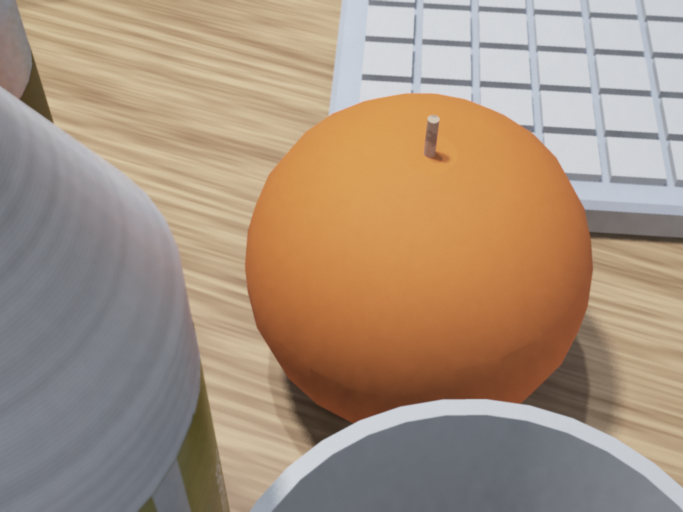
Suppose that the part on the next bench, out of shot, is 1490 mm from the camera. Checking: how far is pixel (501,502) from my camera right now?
181 mm.

